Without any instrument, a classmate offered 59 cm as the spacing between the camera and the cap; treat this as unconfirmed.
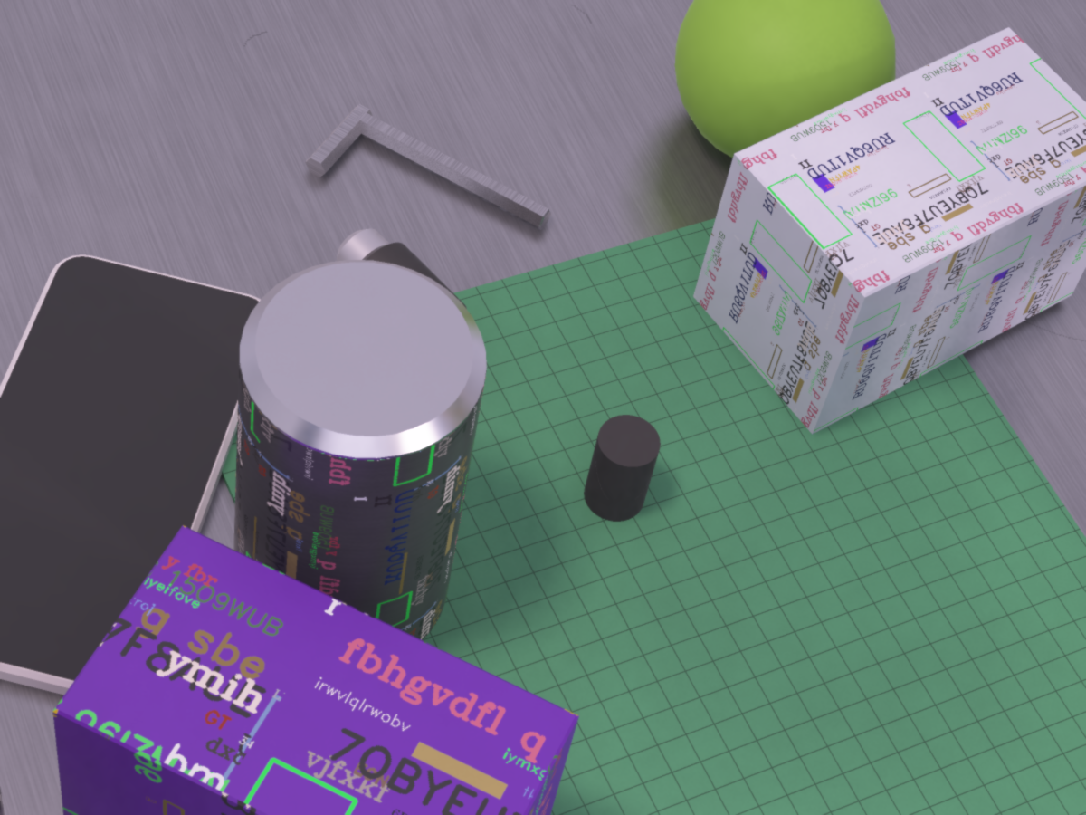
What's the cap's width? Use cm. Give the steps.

Distance: about 71.4 cm
Endpoints: (592, 460), (651, 475)
Size in pixels = sqrt((651 - 592)^2 + (475 - 460)^2) = 61 px
Focal length: about 2290 px
Actual size = distance * size in pixels / focal length = 71.4 * 61 / 2290 = 1.9 cm
